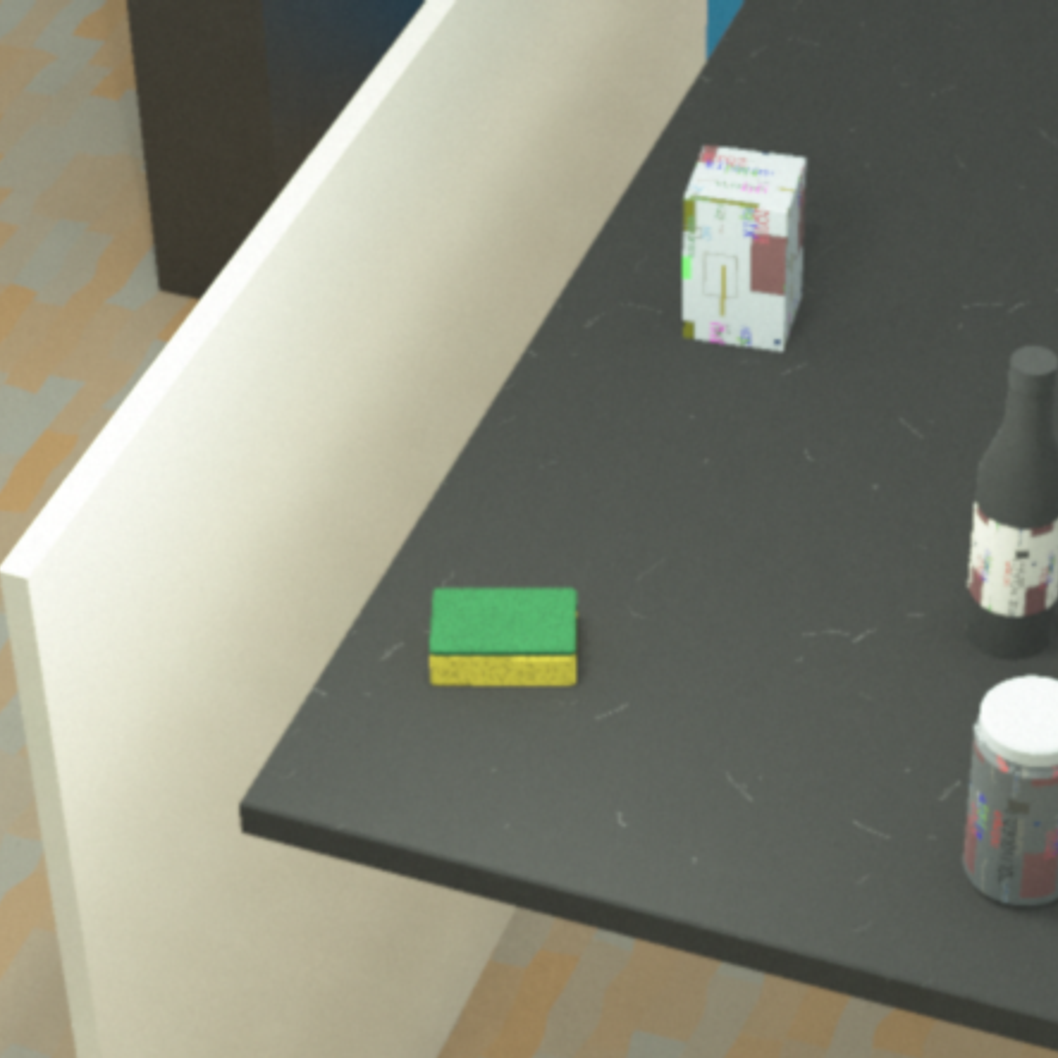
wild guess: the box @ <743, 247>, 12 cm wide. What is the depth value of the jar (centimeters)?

About 213 cm.

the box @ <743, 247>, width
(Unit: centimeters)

About 9 cm.

